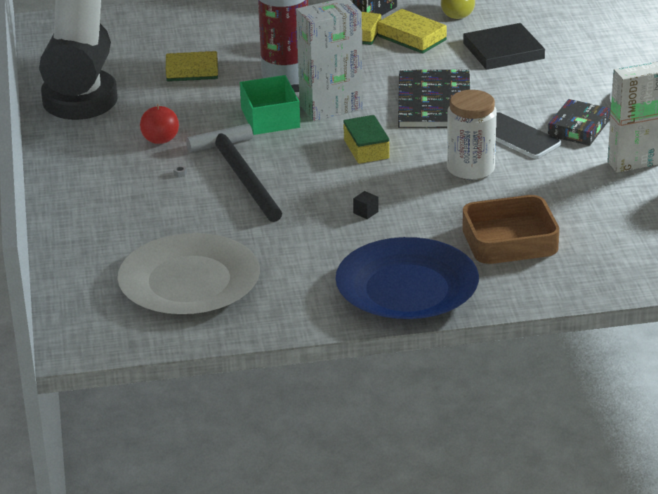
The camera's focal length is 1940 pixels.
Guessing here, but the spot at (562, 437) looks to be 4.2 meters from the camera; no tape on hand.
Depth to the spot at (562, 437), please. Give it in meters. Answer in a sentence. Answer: That's 3.76 meters.
